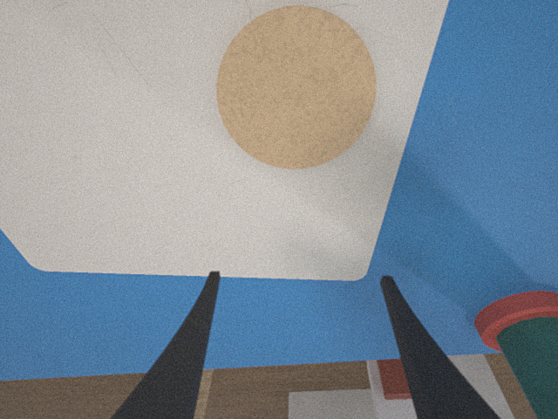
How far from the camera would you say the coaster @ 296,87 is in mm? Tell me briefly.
172 millimetres.
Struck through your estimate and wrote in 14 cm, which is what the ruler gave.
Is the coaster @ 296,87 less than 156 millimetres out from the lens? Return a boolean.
true
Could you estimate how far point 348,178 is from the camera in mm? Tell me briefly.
175 millimetres.
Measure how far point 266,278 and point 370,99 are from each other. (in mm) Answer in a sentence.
I get 156 millimetres.
